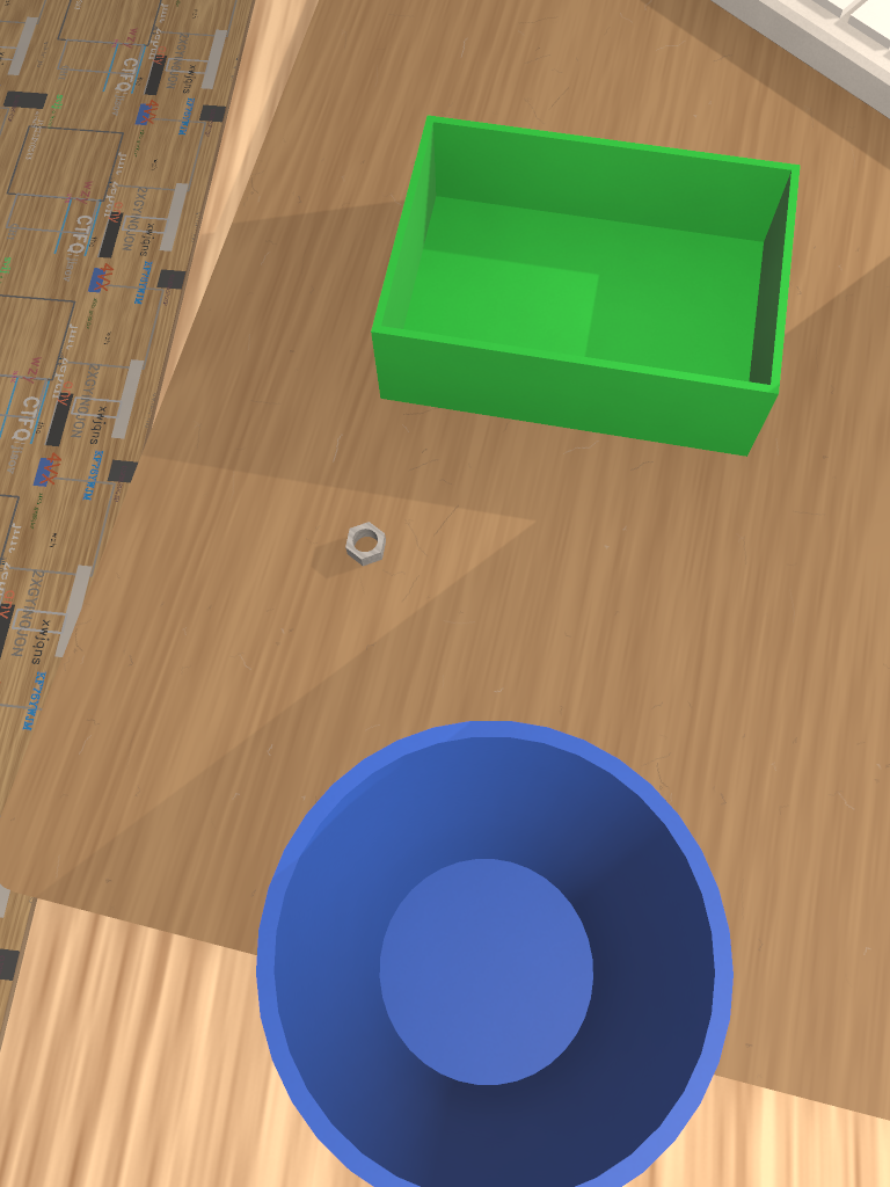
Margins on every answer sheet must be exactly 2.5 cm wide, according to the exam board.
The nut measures 1 cm across.
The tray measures 10 cm across.
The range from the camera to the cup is 25 cm.
